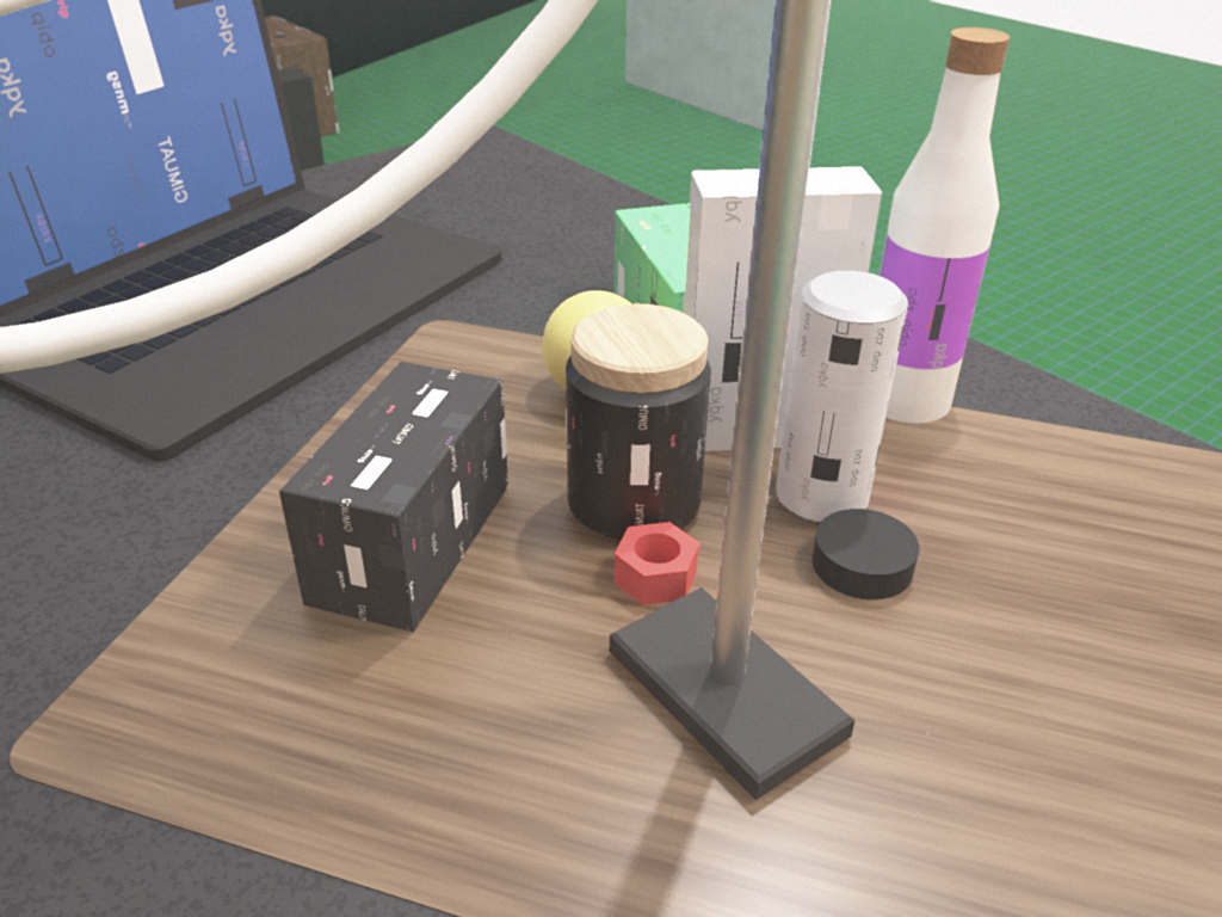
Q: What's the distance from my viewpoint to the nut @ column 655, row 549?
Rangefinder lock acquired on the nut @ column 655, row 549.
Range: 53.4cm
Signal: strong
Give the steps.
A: Depth = 53.4 cm, as given
Answer: 53.4 cm
